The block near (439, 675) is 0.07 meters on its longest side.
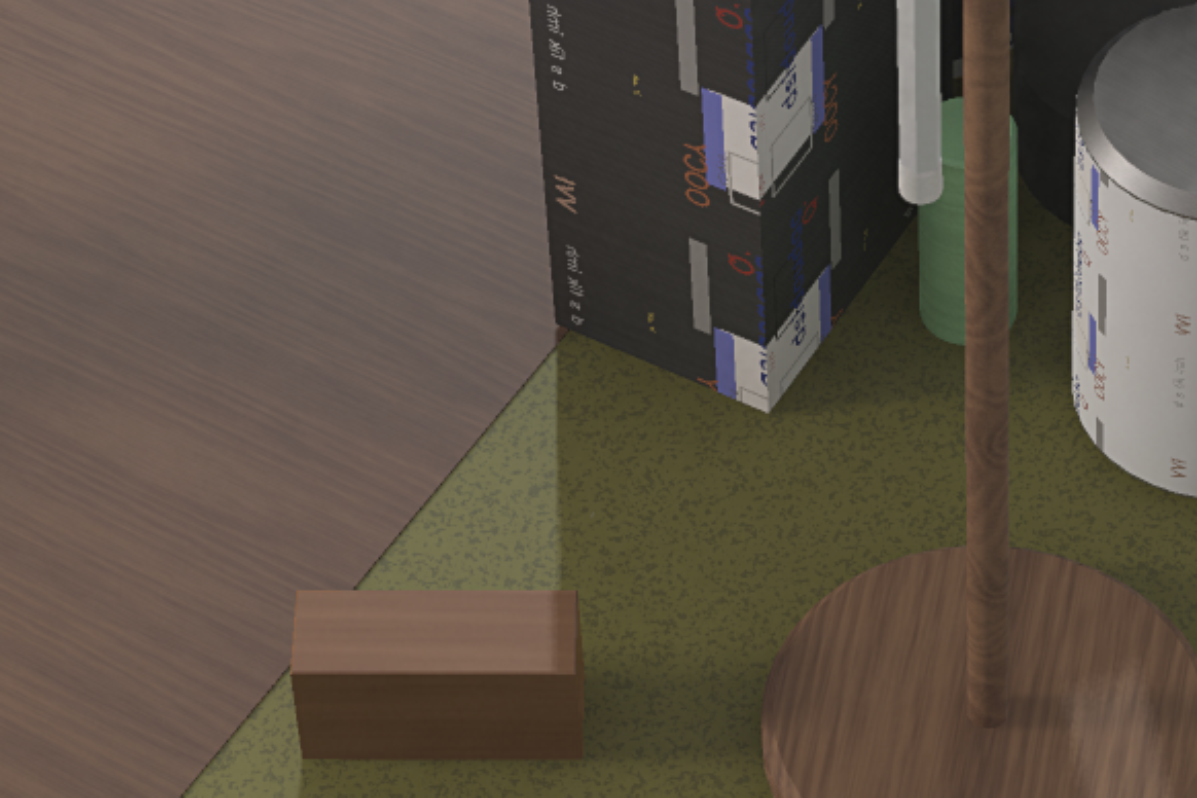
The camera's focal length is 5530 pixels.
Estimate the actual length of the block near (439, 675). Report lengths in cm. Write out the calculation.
Actual size ~ 7.0 cm (from the question)
So the length is 7.0 cm.
